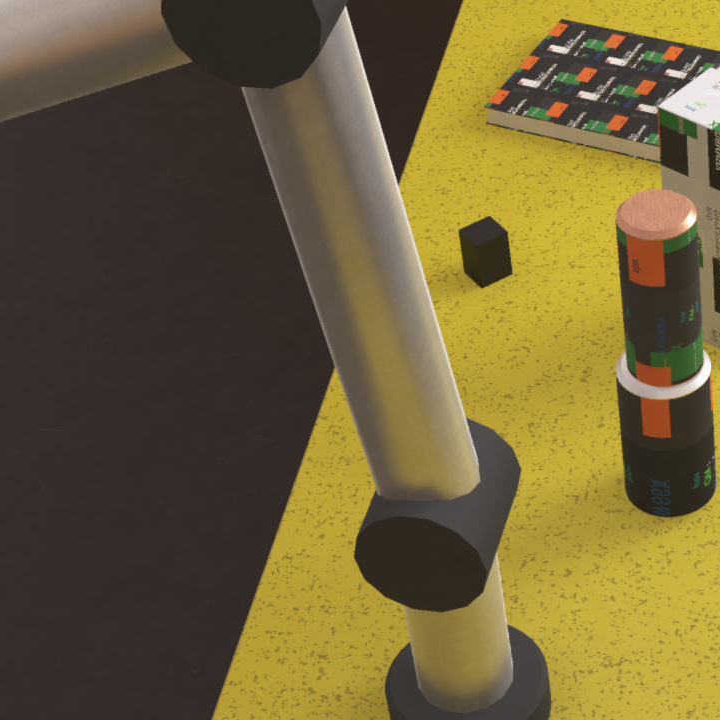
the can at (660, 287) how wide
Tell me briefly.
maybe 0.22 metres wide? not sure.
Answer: It measures about 0.05 metres.
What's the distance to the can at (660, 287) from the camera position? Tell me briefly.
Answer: Depth: 1.4 metres.
